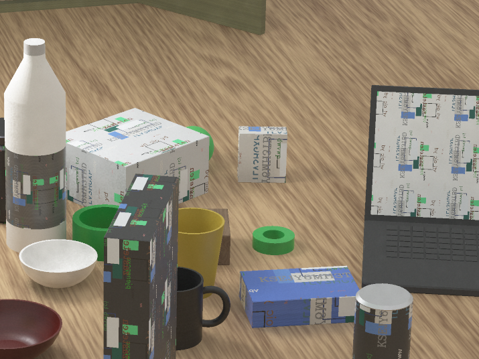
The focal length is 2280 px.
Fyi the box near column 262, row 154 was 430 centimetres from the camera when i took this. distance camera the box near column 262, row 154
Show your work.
Depth = 430.0 cm (from the question)
So the depth is 430.0 cm.
